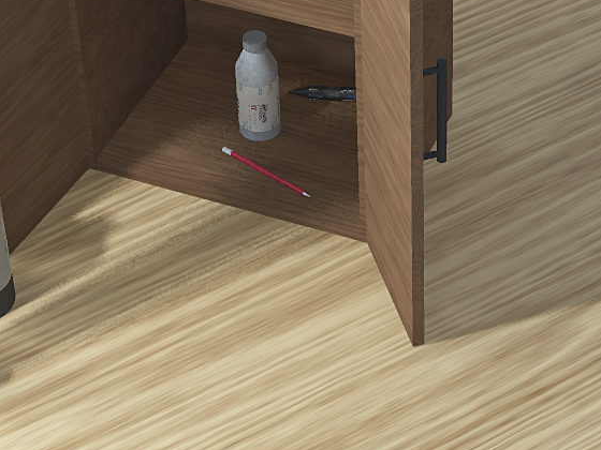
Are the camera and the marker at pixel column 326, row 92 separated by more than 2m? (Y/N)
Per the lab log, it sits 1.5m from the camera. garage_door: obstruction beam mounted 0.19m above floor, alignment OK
N.
